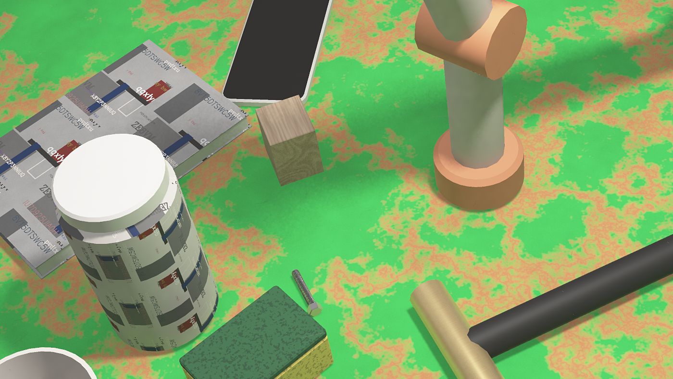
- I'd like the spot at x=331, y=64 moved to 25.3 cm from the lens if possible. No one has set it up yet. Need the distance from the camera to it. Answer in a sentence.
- The range from the camera to the spot at x=331, y=64 is 98.4 cm.
